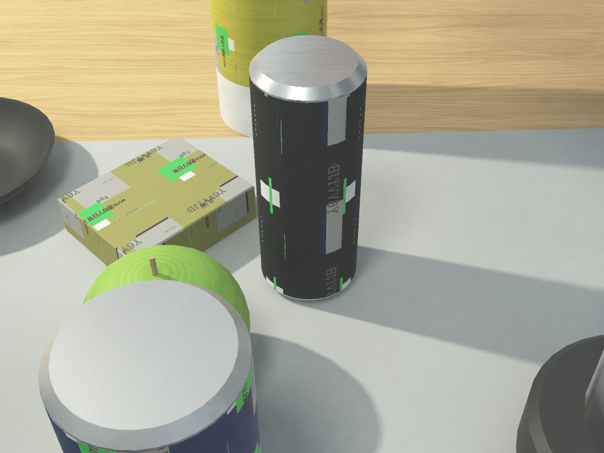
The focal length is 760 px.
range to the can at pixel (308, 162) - 34.5 centimetres
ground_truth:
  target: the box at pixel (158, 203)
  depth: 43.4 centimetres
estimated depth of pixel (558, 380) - 33.1 centimetres
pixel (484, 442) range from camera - 34.9 centimetres
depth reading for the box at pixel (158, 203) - 43.4 centimetres
